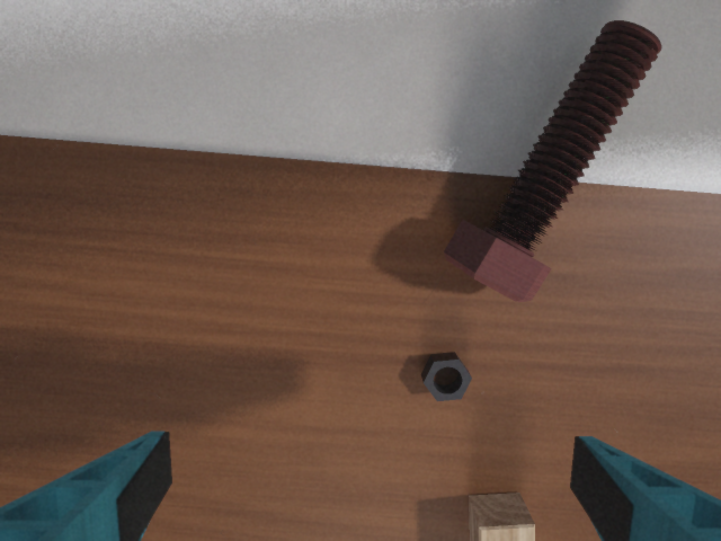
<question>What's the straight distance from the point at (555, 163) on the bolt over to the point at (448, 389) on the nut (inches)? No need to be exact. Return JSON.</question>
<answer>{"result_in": 4}</answer>
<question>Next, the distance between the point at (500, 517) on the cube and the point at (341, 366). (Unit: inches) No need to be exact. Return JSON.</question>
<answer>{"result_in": 3}</answer>
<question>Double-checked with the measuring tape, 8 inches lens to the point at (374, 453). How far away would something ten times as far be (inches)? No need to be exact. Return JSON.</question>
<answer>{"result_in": 80}</answer>
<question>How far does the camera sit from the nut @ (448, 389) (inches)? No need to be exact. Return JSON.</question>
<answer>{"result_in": 8}</answer>
